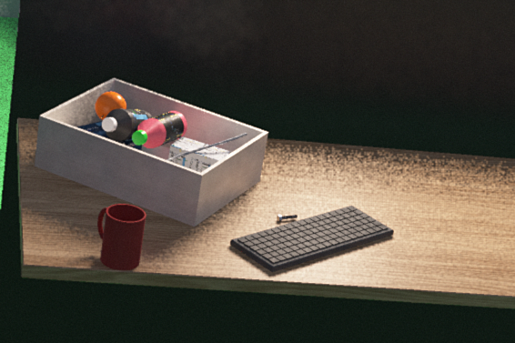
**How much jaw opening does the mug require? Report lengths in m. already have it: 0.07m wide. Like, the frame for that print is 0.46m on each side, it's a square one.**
0.07m

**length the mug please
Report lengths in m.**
0.1m

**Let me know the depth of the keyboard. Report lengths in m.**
2.82m

